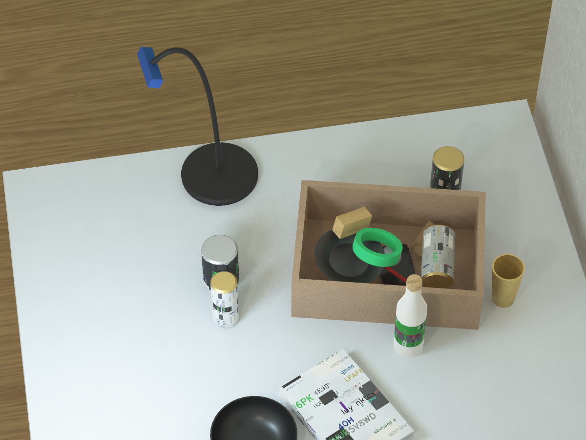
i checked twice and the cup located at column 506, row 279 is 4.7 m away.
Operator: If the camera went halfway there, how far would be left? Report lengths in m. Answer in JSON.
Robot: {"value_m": 2.35}
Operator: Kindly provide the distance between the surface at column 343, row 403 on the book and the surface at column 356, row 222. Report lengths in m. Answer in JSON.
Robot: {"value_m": 0.49}
